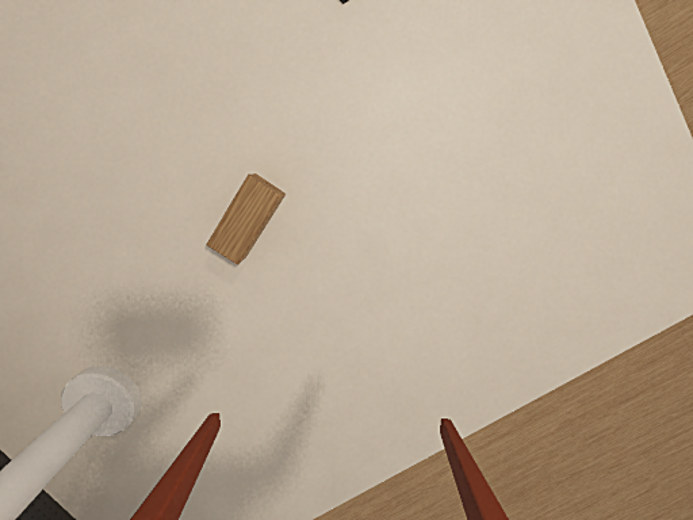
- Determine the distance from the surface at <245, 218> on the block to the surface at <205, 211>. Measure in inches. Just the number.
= 2.6
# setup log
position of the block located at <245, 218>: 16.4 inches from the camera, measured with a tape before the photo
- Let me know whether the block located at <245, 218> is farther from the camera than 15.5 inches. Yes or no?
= Yes.
